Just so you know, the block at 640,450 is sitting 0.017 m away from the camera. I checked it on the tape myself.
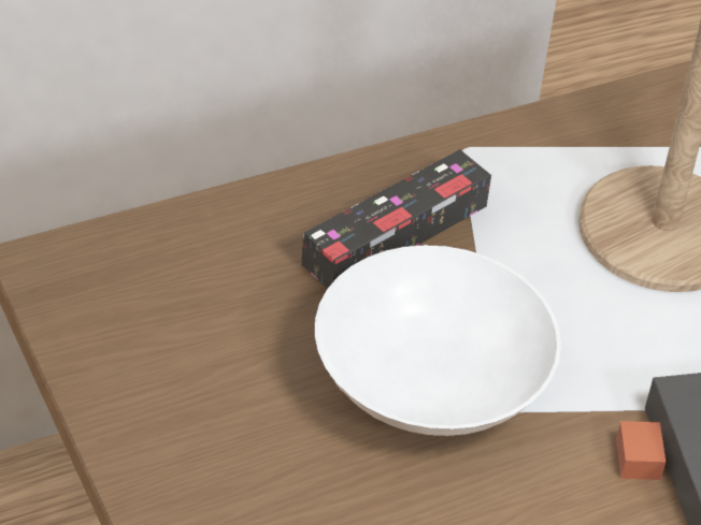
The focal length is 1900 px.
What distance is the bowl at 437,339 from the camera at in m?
1.51 m

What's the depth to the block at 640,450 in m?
0.017 m can't be right. It looks like about 1.42 m.

